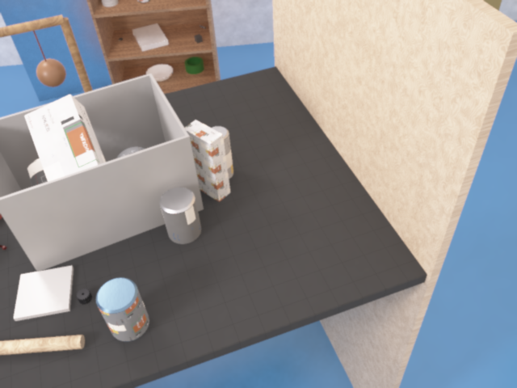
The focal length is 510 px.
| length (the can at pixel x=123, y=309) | 4.9 in. |
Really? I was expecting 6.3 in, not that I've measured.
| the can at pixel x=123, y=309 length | 4.9 in. |
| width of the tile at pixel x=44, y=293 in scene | 4.3 in. |
